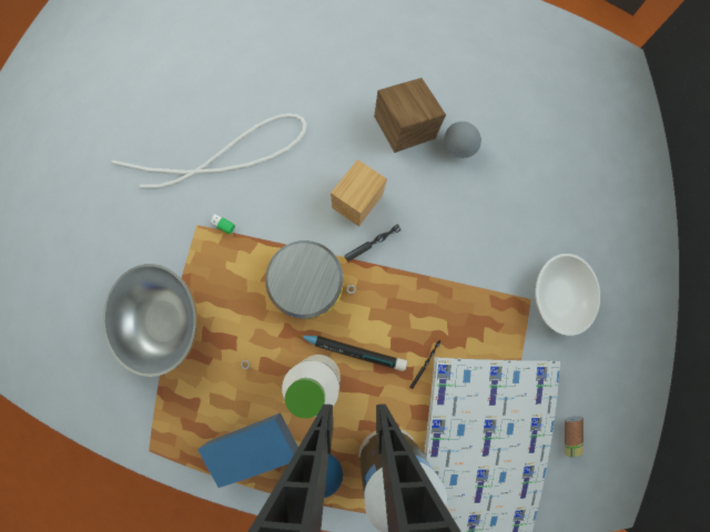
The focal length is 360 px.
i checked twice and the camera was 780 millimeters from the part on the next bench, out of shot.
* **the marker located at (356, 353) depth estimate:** 393 millimeters
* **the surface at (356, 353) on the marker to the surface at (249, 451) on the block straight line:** 163 millimeters
